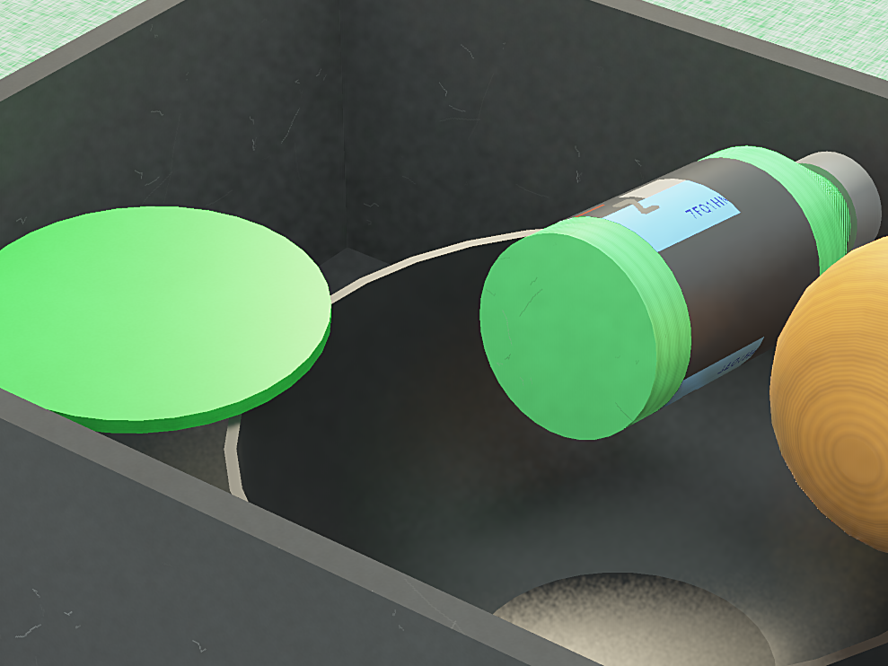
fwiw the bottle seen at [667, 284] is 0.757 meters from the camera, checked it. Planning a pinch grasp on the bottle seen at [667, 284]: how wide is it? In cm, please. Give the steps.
Depth ≈ 75.7 cm (given)
Edge pixels: (638, 187), (730, 370)
Span in pixels = √((730 − 638)² + (370 − 187)²) = 205 px
Focal length ≈ 3080 px
Actual span = depth × span in pixels / focal length = 75.7 × 205 / 3080 = 5.0 cm
